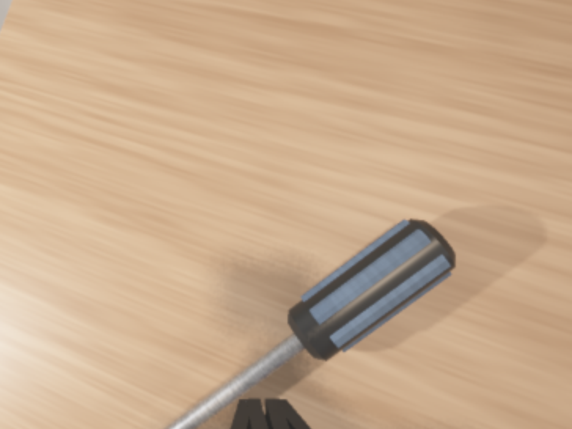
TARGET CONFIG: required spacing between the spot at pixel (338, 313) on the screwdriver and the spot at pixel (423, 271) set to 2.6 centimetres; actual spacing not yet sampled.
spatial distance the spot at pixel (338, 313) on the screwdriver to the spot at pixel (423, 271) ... 3.3 centimetres
